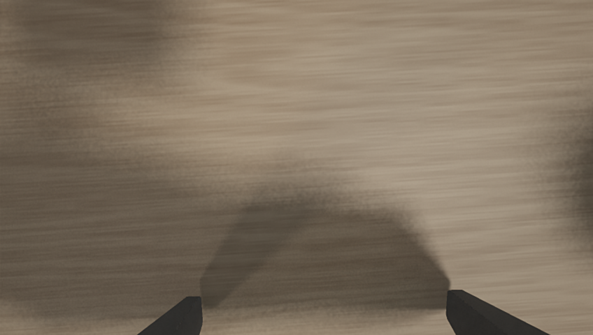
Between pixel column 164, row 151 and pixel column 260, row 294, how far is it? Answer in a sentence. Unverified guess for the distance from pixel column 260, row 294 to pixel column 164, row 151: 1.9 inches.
They're about 2.2 inches apart.

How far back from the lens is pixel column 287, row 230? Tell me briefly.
Around 4.4 inches.

